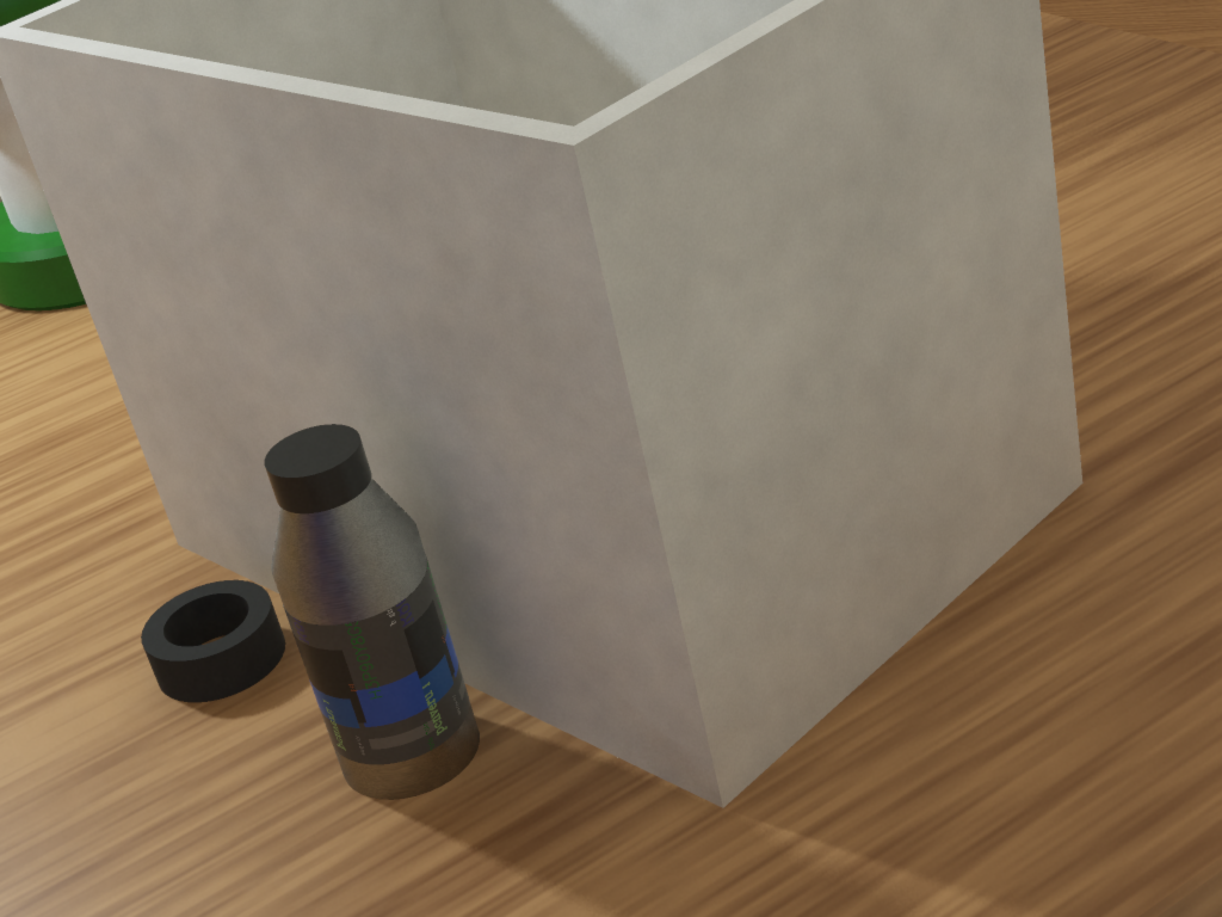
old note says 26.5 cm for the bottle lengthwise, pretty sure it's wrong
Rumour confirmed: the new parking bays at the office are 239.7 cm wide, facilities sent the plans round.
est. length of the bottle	12.5 cm
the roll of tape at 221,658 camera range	68.8 cm
